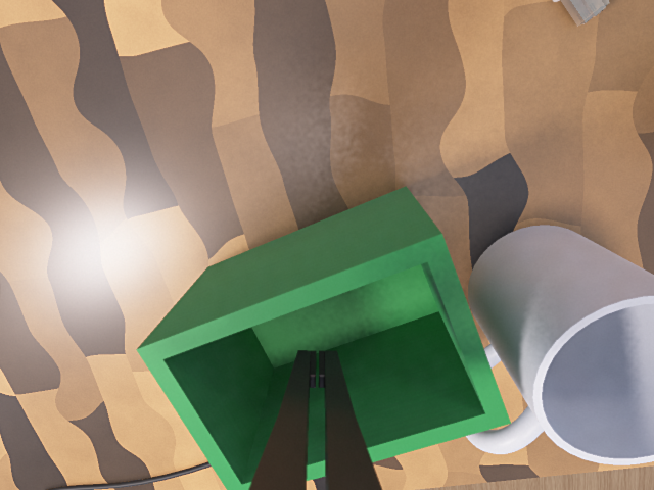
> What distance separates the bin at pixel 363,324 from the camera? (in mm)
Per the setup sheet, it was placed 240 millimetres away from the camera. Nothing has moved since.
240 millimetres
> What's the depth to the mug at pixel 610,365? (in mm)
201 millimetres
